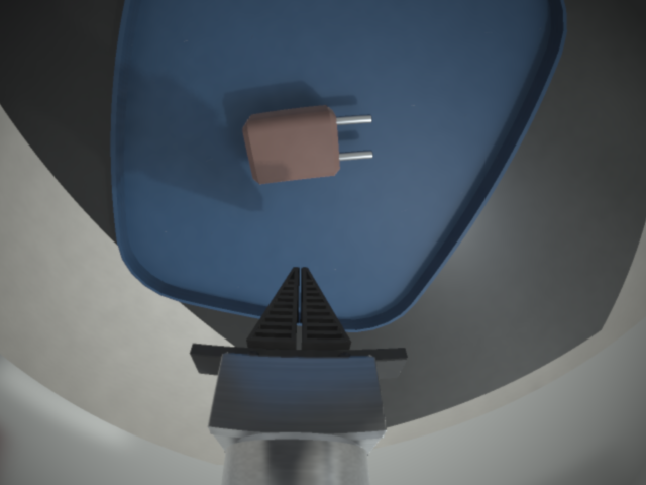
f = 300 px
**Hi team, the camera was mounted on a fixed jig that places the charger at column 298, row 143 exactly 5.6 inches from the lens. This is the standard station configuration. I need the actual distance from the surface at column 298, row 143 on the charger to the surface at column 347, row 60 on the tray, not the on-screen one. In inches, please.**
approx. 2.2 inches

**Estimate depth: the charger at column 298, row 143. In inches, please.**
5.6 inches

